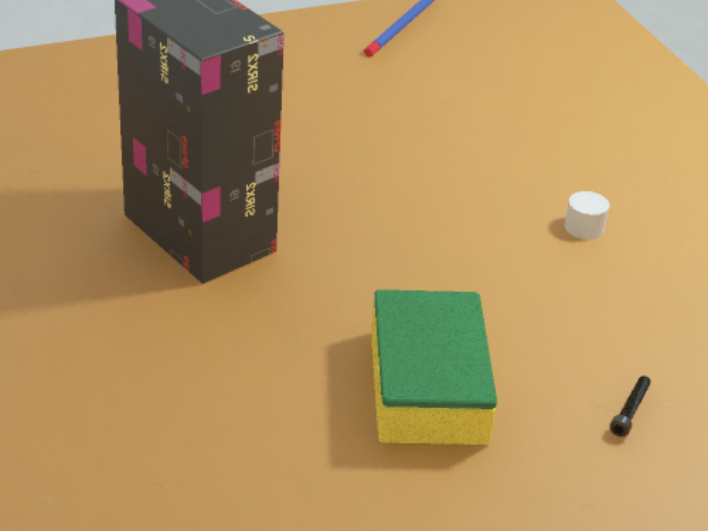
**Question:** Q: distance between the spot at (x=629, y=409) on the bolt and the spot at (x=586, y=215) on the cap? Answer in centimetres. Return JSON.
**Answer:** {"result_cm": 18.4}

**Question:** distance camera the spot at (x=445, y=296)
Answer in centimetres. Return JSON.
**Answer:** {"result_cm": 90.1}

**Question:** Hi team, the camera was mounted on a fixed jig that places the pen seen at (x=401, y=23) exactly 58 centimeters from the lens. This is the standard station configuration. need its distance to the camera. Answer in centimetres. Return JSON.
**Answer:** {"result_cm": 58}

